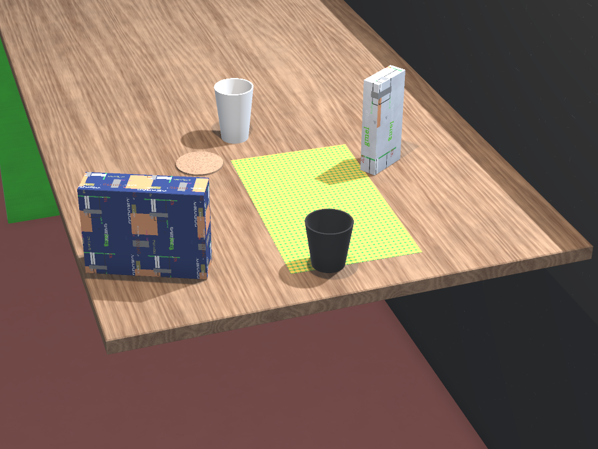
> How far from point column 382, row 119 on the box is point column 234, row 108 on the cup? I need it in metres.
Measured in 3D, the distance from point column 234, row 108 on the cup to point column 382, row 119 on the box is 0.31 m.
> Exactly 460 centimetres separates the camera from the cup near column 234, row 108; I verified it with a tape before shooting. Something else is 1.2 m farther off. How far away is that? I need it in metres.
That would be 5.8 m.
